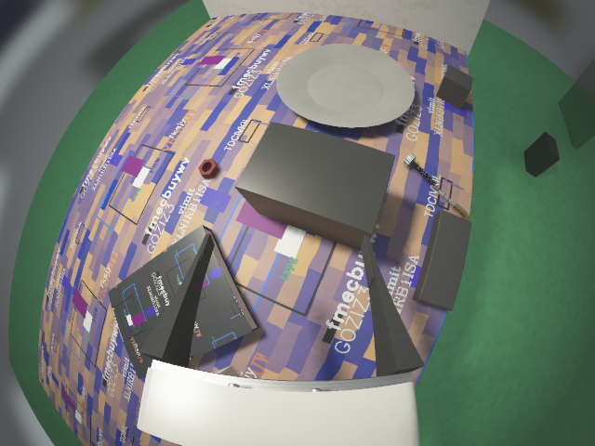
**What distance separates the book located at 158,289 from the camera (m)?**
0.255

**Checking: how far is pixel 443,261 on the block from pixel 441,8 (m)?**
0.545

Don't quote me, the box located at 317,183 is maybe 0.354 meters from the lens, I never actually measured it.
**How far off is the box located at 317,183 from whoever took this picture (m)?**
0.204

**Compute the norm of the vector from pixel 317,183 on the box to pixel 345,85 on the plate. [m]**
0.24

